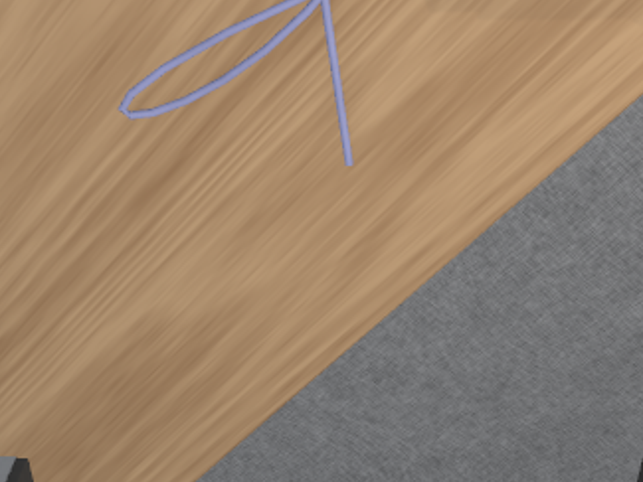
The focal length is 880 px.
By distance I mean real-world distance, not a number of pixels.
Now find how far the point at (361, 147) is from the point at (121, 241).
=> 13.5 cm.
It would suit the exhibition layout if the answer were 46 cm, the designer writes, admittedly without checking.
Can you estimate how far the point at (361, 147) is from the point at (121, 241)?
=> 13.5 cm.
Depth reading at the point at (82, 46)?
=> 40.5 cm.
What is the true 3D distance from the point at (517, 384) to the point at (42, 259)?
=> 123 cm.
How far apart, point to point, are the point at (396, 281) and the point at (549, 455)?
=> 130.2 cm.
